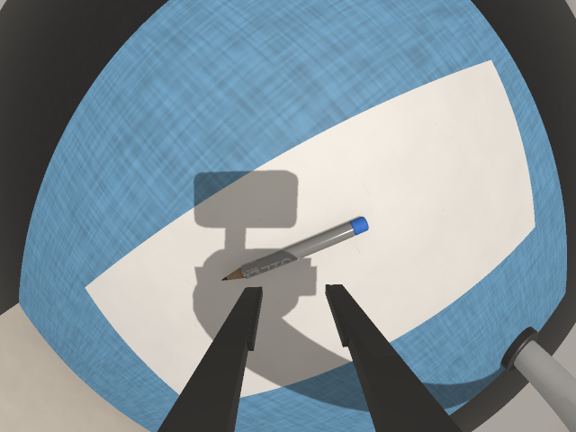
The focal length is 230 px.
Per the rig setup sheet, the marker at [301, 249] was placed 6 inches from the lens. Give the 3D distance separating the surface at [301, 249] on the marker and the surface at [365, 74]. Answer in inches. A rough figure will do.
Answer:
Approx. 5 inches.
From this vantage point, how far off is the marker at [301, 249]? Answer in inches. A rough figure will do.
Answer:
6 inches.
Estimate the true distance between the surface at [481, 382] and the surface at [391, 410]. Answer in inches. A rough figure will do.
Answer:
Approx. 17 inches.
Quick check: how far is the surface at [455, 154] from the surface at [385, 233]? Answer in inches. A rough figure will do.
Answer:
Approx. 4 inches.
